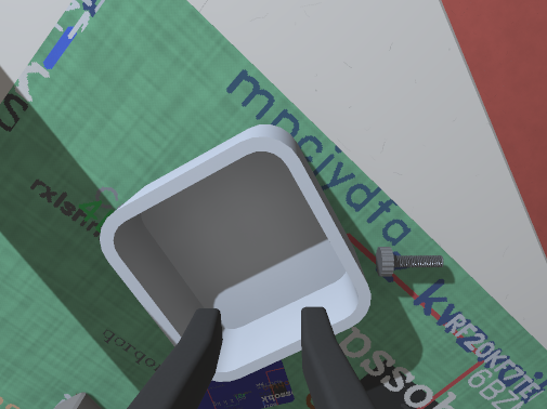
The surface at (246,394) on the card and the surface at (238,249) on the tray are 0.12 metres apart.
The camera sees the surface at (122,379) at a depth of 0.3 metres.
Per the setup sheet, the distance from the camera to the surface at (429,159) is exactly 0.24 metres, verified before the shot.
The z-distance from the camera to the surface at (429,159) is 0.24 metres.
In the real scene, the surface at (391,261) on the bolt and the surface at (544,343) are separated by 0.15 metres, point to point.
